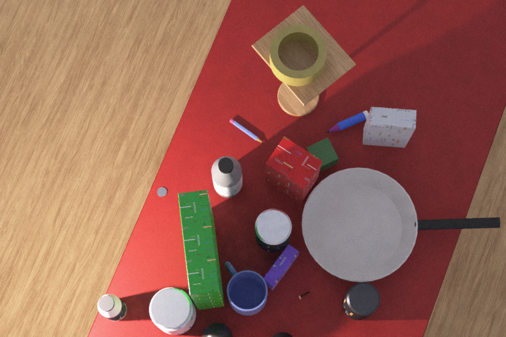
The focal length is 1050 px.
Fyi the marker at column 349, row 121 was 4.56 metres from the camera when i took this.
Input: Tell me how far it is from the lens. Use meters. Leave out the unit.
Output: 4.56
